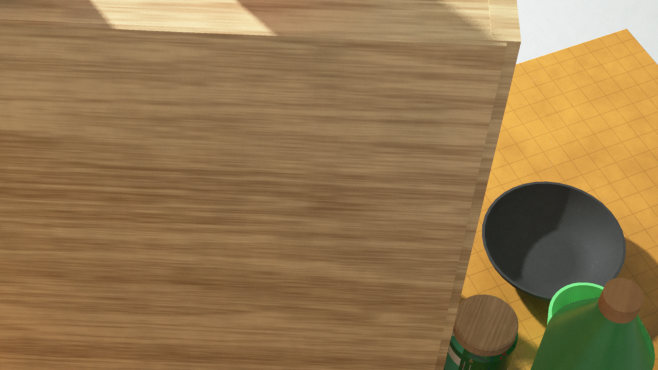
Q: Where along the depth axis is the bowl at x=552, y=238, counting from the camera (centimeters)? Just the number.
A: 120.1
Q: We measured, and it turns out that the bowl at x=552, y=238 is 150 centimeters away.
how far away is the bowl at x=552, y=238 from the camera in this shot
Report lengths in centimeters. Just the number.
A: 150
